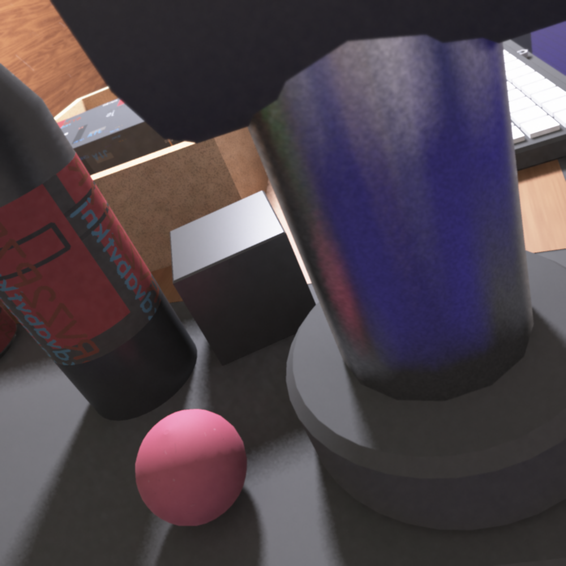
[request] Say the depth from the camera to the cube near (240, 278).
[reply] 22.9 centimeters.
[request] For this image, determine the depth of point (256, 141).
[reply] 12.8 centimeters.
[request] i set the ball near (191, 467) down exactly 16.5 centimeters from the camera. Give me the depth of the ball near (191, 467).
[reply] 16.5 centimeters.
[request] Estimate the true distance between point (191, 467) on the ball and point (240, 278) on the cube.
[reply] 9 centimeters.
